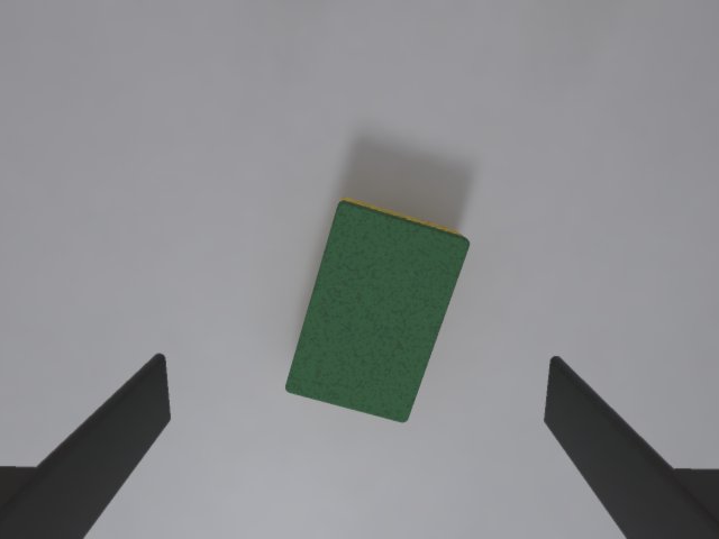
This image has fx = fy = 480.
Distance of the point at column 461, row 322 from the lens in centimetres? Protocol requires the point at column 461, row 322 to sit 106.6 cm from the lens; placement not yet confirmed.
22.6
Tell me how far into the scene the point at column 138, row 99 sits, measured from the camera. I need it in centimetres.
20.3
